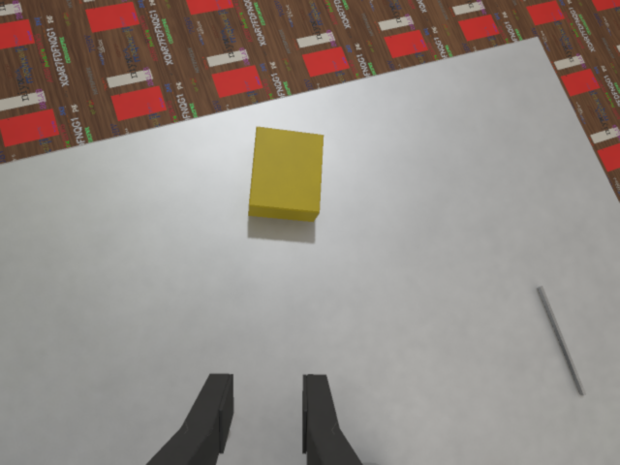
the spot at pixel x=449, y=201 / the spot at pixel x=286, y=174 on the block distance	136 mm.
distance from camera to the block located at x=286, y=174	278 mm.
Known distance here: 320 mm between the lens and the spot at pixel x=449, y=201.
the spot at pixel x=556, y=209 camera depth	334 mm.
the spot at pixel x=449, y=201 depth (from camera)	320 mm.
